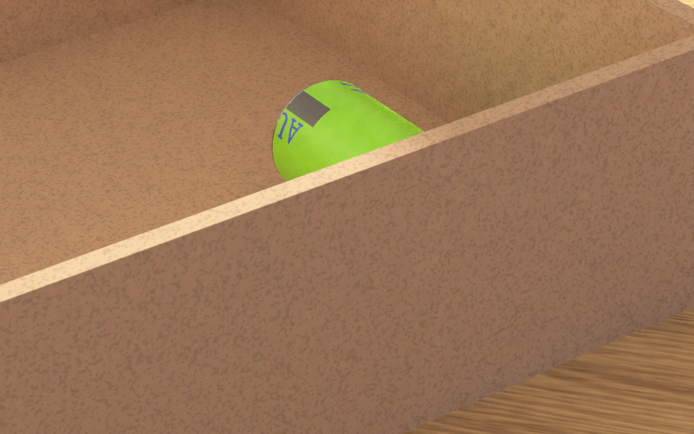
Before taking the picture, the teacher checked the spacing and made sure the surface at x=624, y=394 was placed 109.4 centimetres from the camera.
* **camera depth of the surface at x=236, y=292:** 97.6 centimetres
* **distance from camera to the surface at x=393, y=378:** 105.6 centimetres
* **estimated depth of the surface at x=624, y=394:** 109.4 centimetres
